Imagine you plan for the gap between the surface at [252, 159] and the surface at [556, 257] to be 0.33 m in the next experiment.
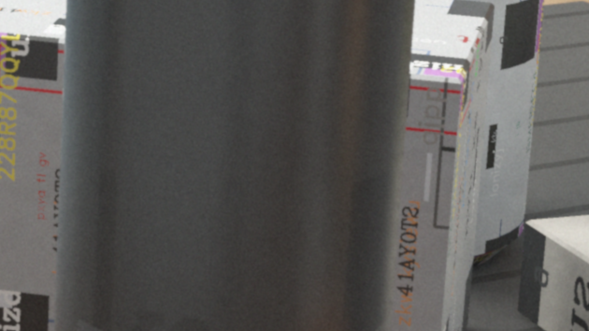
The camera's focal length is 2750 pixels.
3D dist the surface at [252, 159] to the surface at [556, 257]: 0.23 m
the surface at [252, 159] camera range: 0.4 m
